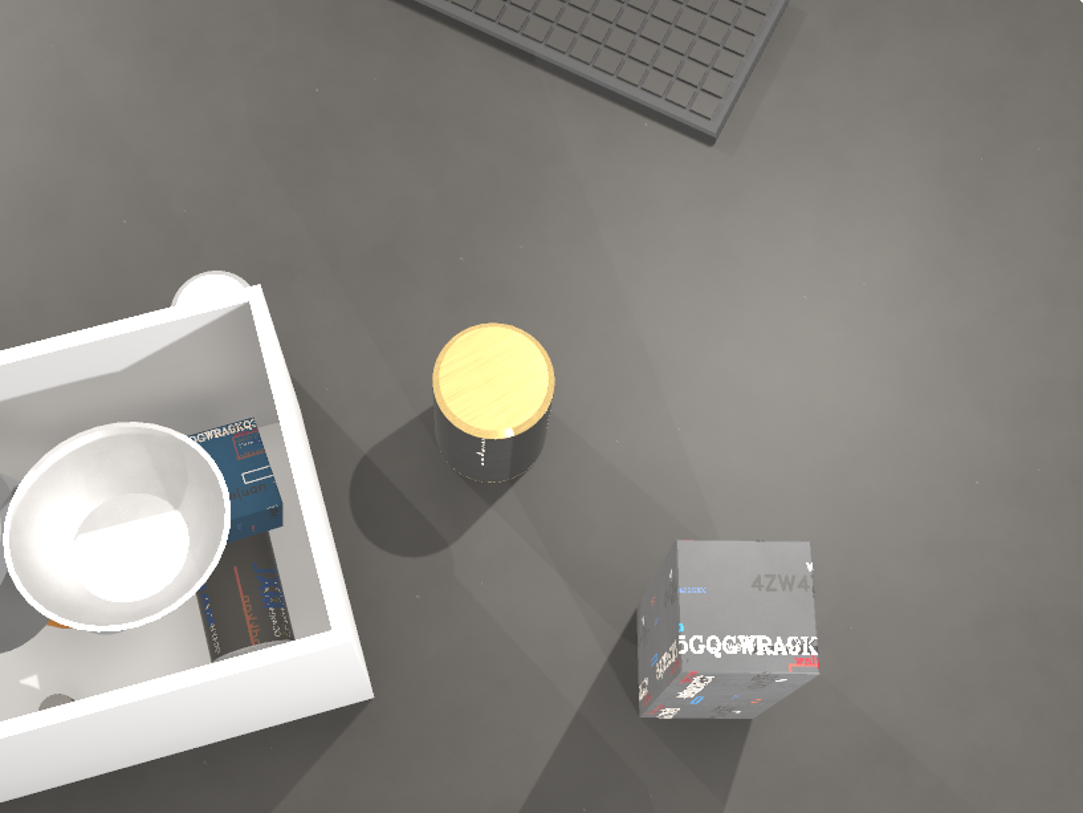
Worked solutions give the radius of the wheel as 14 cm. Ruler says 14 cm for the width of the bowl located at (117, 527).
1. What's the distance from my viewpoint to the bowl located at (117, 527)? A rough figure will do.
~100 cm
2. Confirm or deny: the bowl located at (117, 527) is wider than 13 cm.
Yes
